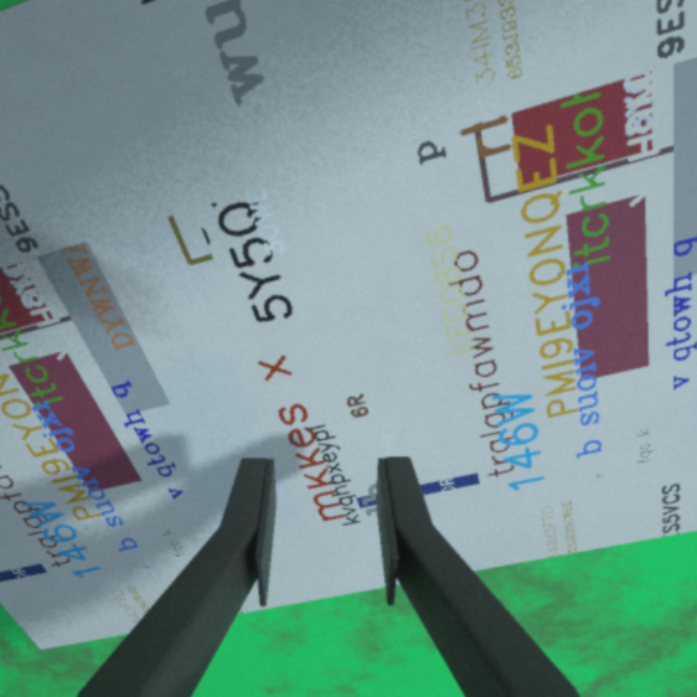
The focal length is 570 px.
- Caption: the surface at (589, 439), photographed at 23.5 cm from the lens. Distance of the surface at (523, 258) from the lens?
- 19.7 cm
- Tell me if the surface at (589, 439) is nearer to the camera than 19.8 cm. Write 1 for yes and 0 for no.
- 0
